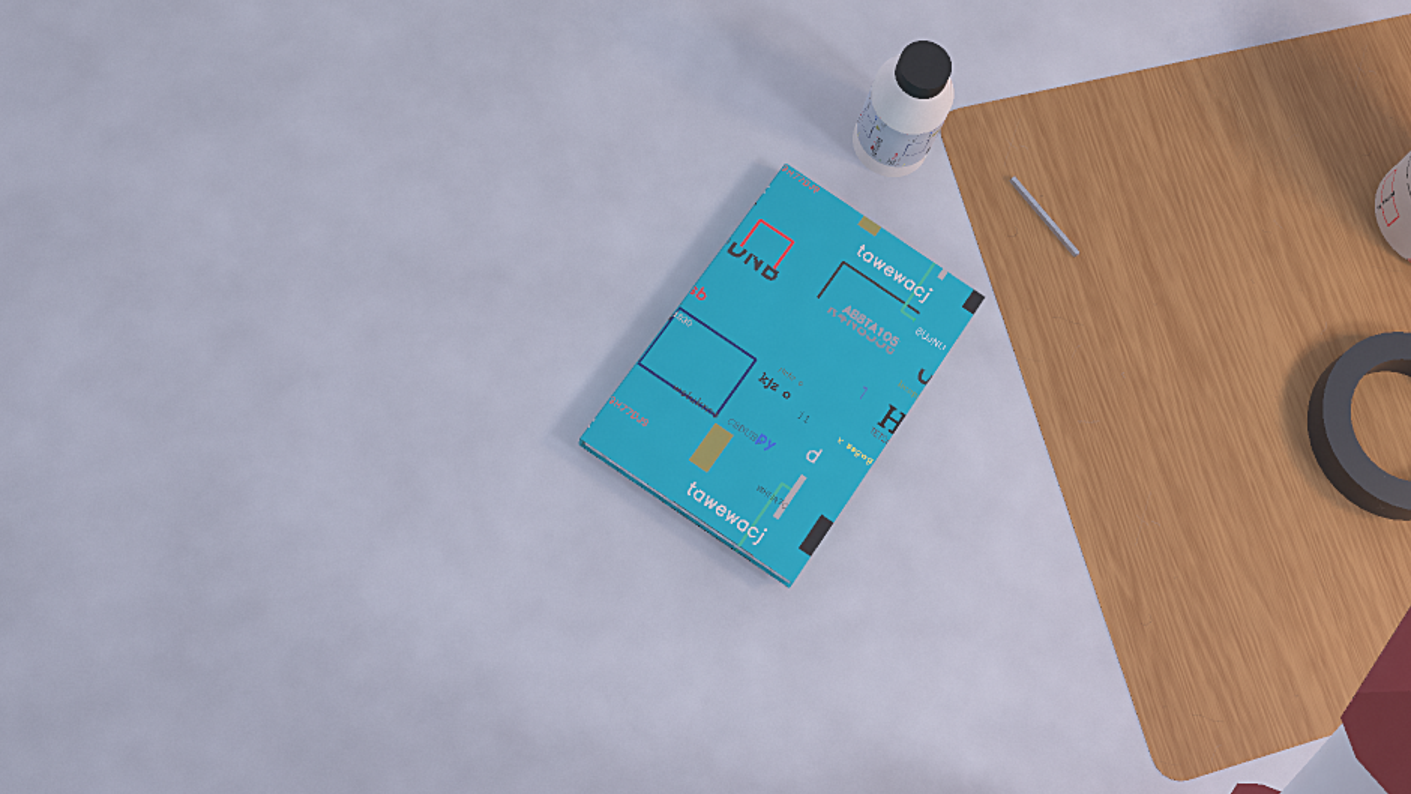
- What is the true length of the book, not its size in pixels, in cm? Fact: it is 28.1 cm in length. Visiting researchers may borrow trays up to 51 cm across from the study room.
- 28.1 cm
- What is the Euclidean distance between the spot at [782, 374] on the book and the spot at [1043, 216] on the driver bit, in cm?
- 26.3 cm
